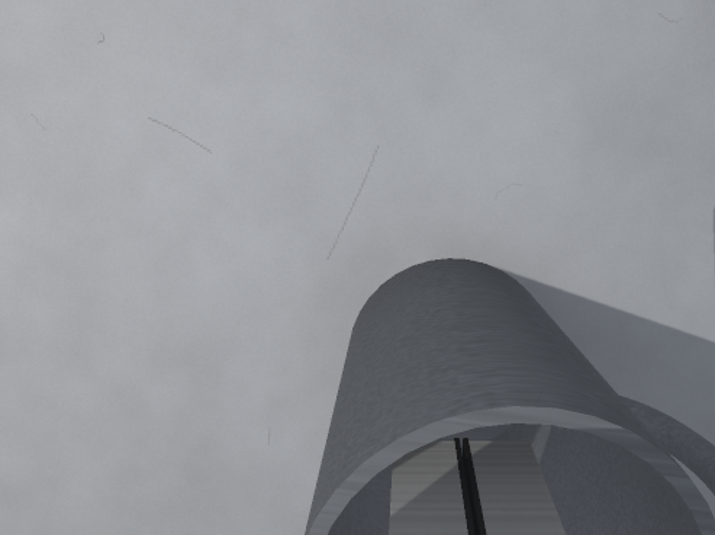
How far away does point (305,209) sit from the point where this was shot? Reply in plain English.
Roughly 7.6 inches from the viewpoint.
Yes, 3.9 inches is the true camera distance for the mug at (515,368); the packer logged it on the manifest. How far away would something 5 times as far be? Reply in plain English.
It works out to 19.5 inches.
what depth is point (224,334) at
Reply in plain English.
8.1 inches.
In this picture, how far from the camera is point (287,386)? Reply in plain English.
8.2 inches from the camera.
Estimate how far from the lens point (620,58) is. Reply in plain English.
That's 6.8 inches.
